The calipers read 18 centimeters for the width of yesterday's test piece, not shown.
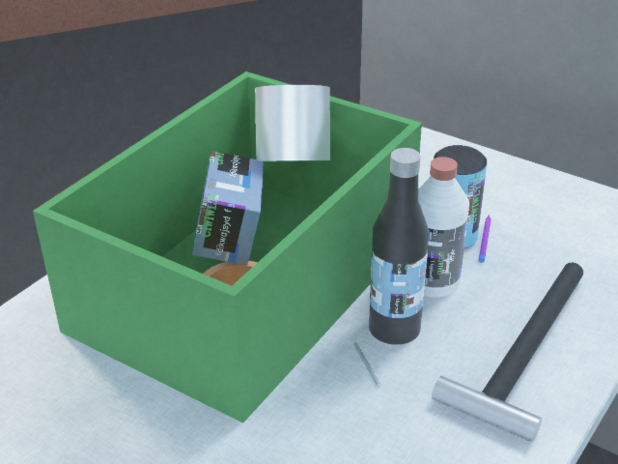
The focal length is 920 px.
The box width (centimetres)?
6.6 centimeters
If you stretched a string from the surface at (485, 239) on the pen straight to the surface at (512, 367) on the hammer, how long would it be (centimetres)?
25.2 centimeters
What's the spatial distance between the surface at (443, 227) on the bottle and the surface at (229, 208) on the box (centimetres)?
24.4 centimeters
